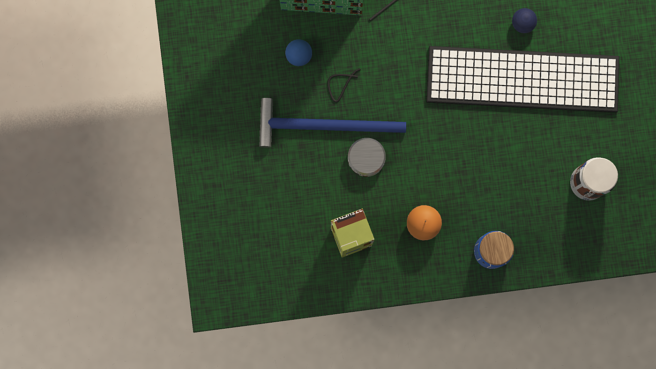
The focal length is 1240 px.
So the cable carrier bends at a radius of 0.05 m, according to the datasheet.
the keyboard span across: 0.13 m
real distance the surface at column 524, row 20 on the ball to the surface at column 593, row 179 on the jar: 0.4 m
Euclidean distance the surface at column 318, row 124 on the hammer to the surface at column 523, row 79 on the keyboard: 0.48 m
